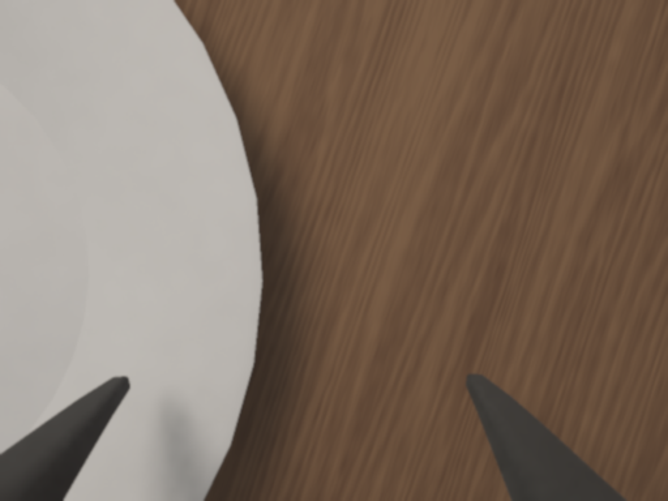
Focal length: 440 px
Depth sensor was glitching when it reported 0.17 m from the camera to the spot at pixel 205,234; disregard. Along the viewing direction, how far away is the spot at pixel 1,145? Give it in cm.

13.8

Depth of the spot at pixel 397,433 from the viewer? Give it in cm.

14.3

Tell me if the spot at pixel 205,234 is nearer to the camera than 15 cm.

Yes.

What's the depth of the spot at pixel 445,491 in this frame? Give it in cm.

14.3

